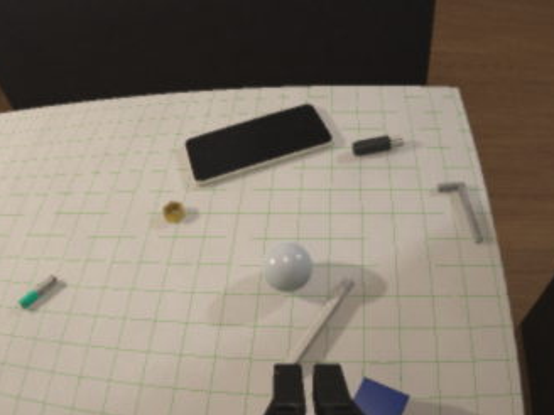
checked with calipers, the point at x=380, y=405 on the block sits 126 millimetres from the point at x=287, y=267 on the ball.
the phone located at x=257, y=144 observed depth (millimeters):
492
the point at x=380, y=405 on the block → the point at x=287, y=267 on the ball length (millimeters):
126
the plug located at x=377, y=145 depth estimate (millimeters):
466
